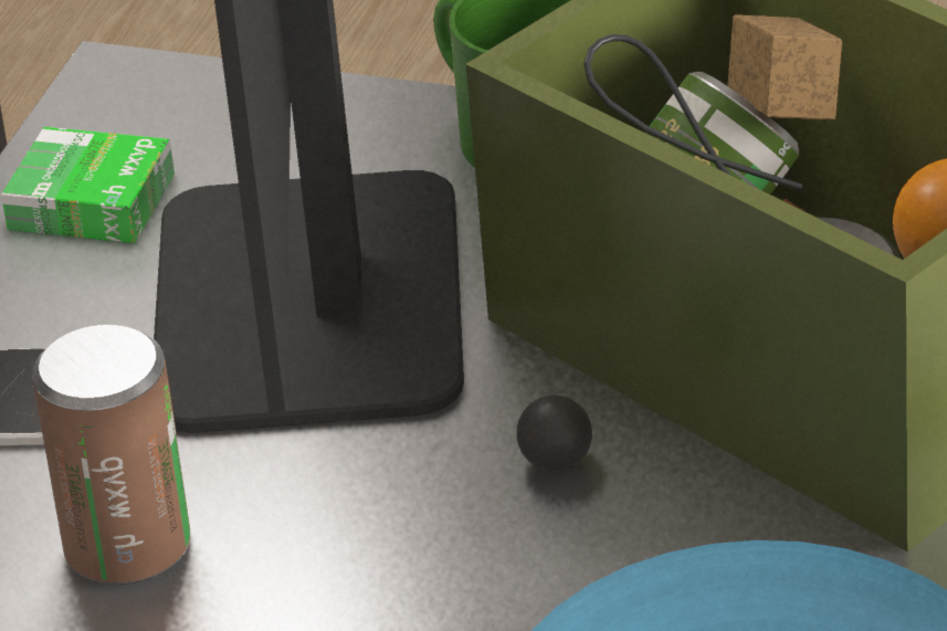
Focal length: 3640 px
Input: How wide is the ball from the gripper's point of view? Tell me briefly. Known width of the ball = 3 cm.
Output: The stated value is 3 cm.
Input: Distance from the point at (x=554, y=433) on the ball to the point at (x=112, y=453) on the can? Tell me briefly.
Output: 18 cm
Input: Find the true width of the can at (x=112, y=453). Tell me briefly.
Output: 5 cm wide.
